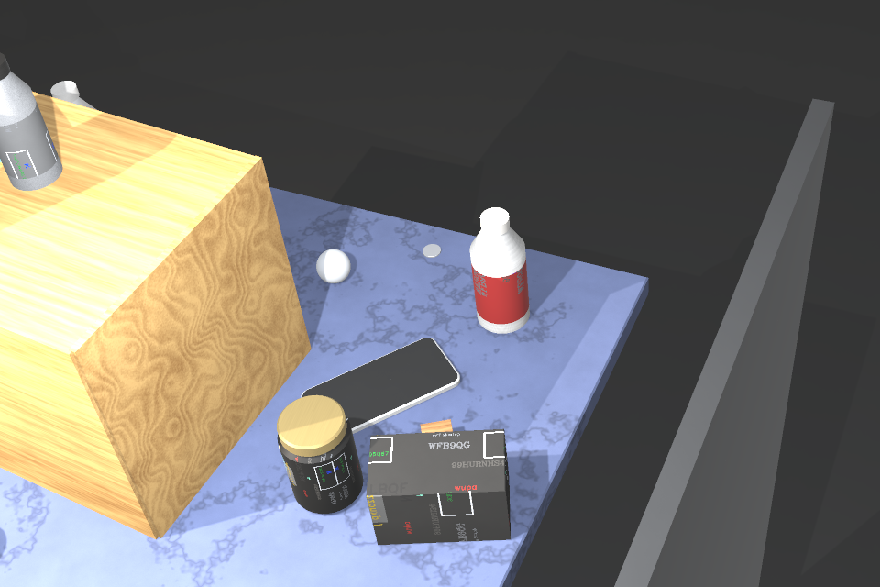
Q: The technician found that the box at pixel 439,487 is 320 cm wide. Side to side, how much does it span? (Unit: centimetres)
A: I think there's been a mix-up: it looks like 13 cm, not 320 cm.
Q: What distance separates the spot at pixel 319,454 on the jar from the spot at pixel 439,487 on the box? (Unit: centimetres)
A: 11.6 cm.
